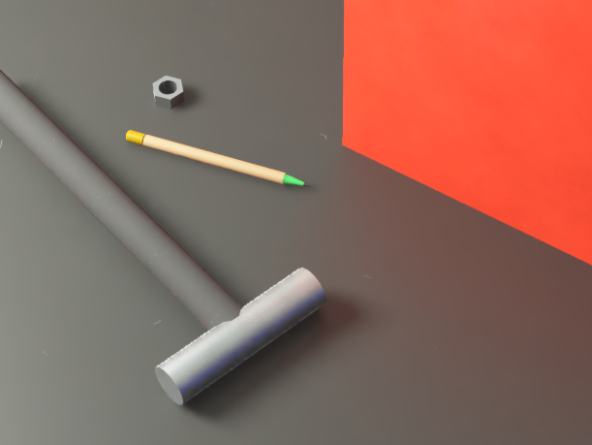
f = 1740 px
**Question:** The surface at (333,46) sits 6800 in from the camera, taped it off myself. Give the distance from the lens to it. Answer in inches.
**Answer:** That 6800 in doesn't fit this picture. I'd estimate 47.3 in.

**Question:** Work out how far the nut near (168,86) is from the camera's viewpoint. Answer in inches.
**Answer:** Roughly 46.3 in

